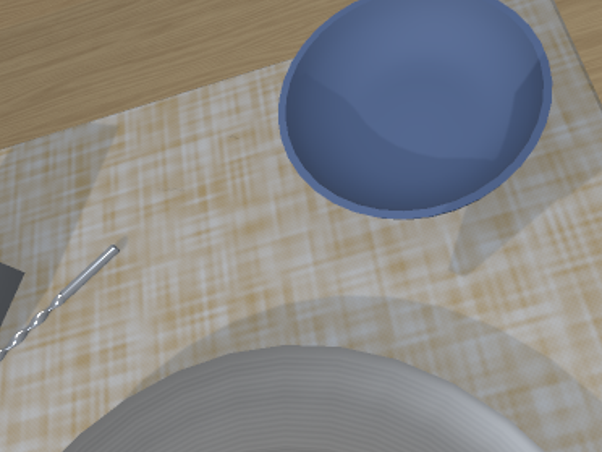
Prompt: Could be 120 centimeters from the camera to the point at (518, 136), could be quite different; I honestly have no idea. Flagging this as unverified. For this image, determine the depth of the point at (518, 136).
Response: 21.6 centimeters

